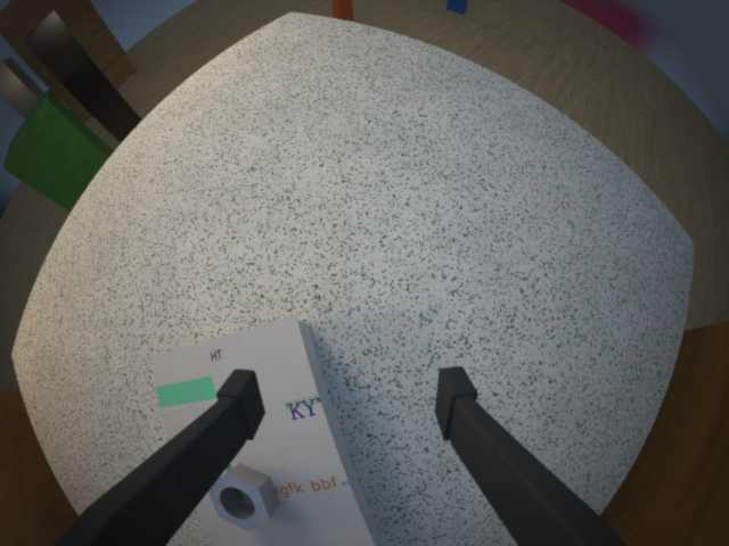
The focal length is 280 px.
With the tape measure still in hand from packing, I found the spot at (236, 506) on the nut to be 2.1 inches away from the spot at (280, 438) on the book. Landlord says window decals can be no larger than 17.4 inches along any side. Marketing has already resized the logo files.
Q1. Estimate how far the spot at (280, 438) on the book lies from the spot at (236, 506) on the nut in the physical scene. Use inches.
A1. The stated value is 2.1 inches.

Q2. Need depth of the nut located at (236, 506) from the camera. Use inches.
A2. 4.2 inches.

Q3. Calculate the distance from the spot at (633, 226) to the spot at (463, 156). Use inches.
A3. 7 inches

